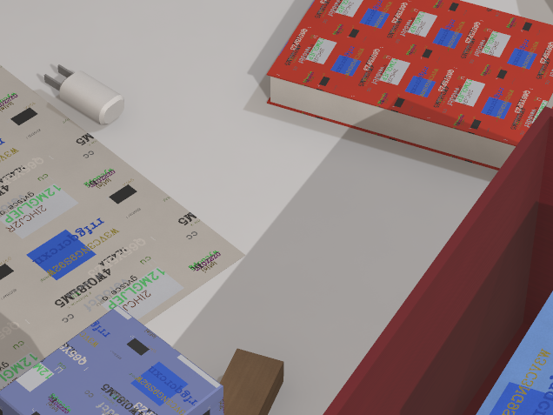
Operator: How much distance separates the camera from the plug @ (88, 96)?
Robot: ~134.3 cm
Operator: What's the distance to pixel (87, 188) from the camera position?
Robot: ~130.8 cm
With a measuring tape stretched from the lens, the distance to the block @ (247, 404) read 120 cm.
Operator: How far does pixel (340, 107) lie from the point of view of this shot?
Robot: ~138.5 cm
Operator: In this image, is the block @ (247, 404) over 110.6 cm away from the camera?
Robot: yes
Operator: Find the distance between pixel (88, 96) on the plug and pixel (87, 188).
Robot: ~7.2 cm
